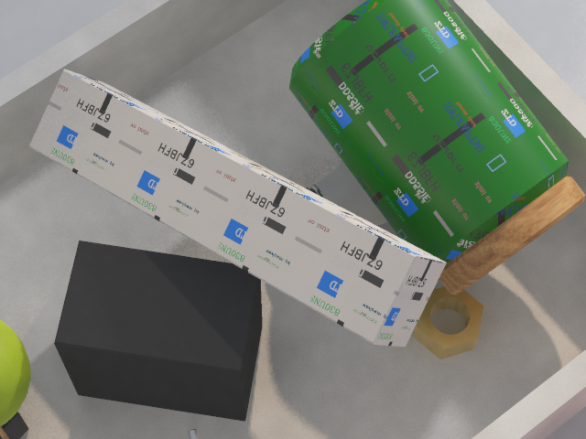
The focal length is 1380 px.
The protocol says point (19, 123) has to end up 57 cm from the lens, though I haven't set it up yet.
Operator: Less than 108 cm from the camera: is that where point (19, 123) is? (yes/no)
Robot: yes
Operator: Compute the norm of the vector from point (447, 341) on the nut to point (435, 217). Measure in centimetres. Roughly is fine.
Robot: 9 cm
